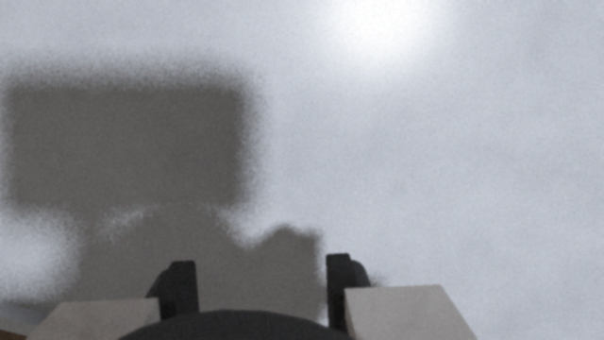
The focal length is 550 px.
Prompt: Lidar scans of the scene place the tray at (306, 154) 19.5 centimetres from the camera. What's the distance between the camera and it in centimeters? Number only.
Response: 19.5

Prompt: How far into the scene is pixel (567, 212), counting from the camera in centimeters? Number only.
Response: 20.1

